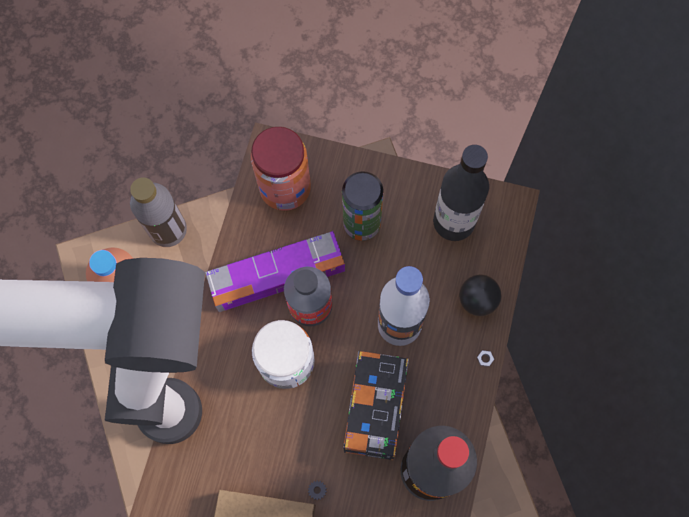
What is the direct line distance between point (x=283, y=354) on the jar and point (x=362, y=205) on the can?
Straight line: 21.2 cm.
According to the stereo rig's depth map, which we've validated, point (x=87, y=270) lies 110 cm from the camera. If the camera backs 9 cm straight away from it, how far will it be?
That would be 119 cm.
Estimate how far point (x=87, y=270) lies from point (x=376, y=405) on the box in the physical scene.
It comes to 39 cm.
